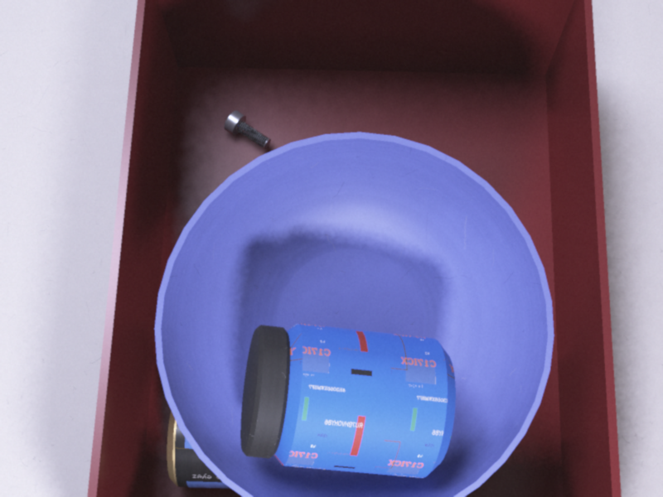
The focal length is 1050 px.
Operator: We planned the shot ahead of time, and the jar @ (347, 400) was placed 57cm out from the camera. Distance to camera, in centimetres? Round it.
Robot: 57cm
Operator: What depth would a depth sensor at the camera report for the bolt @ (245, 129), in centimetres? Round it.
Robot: 81cm
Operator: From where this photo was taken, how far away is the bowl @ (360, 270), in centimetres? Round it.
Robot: 66cm
